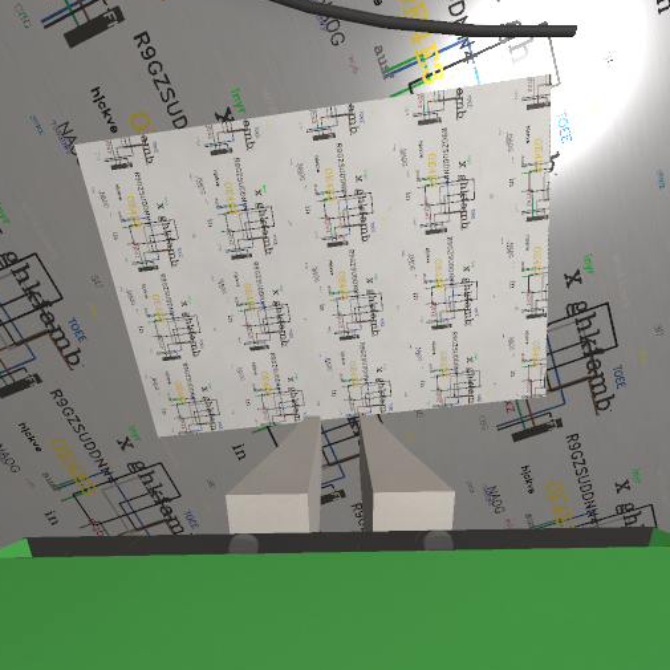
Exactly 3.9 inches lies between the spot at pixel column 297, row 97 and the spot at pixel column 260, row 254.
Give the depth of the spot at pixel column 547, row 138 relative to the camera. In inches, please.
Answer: 9.6
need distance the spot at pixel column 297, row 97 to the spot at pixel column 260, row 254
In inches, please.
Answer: 3.9
